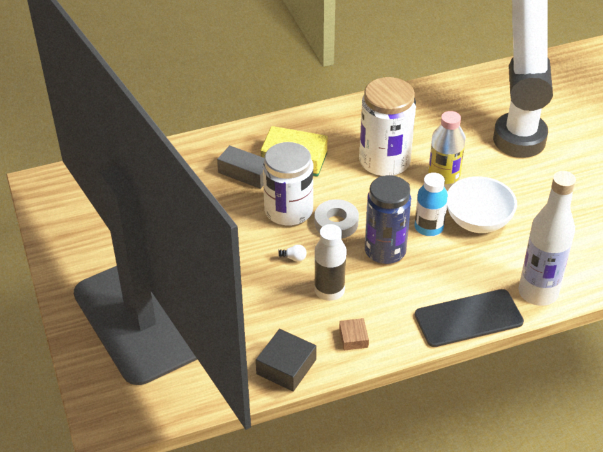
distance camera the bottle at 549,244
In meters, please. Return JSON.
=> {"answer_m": 1.52}
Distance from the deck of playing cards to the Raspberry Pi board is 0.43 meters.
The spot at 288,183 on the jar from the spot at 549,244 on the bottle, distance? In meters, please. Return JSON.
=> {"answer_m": 0.4}
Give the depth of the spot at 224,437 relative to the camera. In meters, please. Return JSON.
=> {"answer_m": 2.27}
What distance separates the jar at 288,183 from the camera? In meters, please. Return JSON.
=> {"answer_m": 1.65}
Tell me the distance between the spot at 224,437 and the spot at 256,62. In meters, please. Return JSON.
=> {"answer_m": 1.29}
